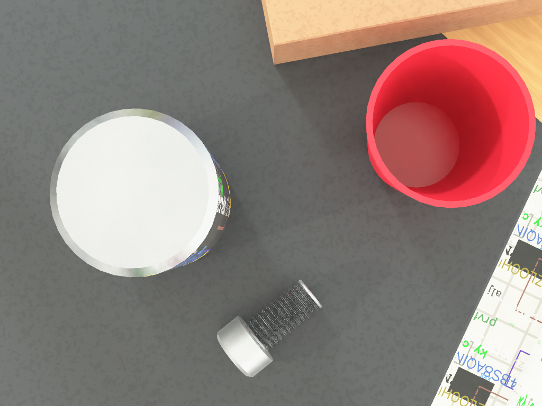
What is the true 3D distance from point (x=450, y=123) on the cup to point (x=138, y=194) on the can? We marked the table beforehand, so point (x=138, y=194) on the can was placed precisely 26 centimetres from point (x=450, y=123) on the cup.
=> 26 centimetres
